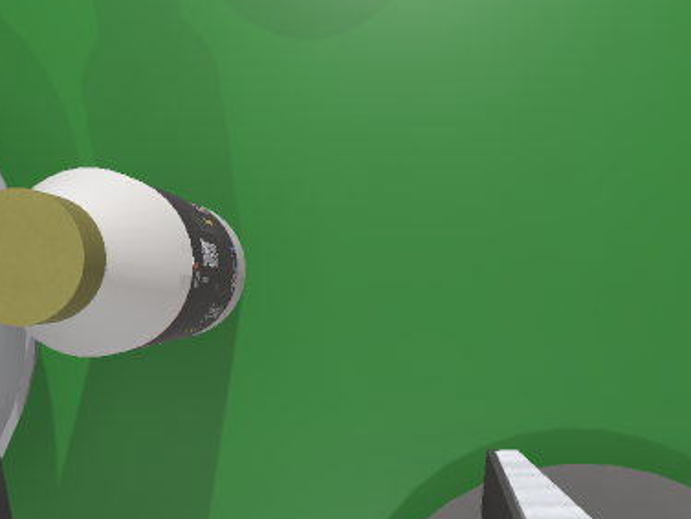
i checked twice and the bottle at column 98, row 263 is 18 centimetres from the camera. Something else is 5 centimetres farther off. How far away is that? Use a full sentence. Going by the figure you gave, it's 23 centimetres.
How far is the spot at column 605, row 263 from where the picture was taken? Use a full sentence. Relative to the camera, the spot at column 605, row 263 sits at a depth of 29.4 centimetres.
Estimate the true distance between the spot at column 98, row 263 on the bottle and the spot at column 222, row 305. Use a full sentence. Taking depth into account, the spot at column 98, row 263 on the bottle and the spot at column 222, row 305 are 10 centimetres apart.
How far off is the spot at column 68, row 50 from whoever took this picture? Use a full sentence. The distance from the camera to the spot at column 68, row 50 is 31 centimetres.
